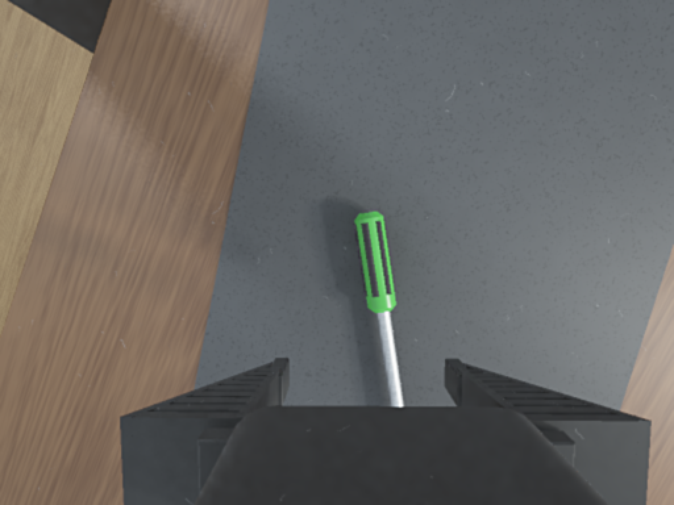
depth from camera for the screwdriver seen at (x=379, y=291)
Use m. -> 0.209 meters
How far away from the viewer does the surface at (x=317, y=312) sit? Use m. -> 0.228 meters
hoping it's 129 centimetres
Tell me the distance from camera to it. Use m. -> 0.228 meters
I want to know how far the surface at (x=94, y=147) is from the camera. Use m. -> 0.223 meters
